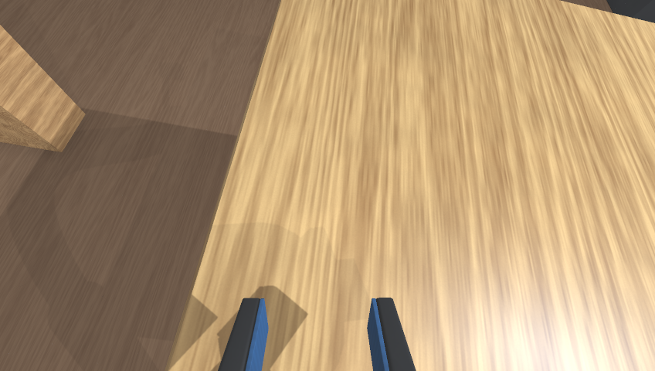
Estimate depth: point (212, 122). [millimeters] 1151
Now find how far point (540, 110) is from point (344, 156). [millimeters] 169
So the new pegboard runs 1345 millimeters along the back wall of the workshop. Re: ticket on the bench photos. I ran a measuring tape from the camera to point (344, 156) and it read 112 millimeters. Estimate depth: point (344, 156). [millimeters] 112
